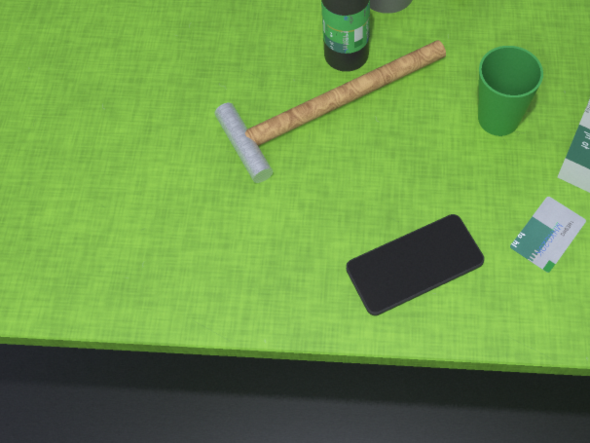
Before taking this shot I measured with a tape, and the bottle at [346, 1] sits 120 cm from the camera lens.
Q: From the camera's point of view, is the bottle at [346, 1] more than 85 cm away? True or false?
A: True
